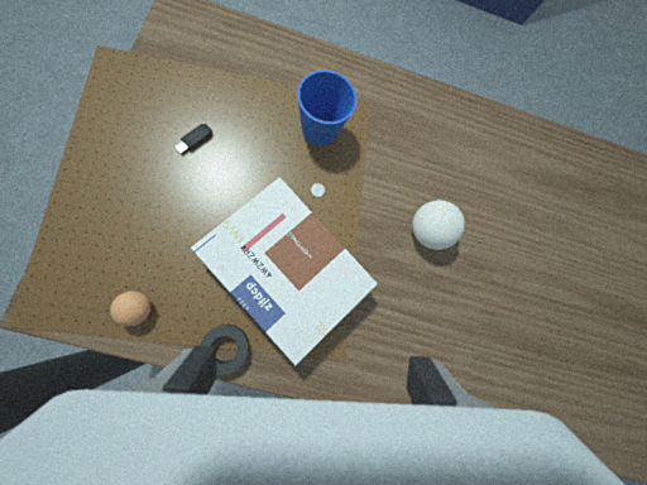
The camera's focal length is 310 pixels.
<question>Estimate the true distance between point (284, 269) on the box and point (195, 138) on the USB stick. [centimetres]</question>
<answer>22.2</answer>
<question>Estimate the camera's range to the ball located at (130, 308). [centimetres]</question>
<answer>34.3</answer>
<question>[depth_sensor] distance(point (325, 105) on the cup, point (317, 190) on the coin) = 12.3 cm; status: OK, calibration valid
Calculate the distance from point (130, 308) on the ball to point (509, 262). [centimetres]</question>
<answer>51.4</answer>
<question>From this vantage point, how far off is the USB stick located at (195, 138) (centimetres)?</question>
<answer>42</answer>
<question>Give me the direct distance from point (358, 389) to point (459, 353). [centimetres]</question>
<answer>15.2</answer>
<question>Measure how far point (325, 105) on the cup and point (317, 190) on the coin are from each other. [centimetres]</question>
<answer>12.3</answer>
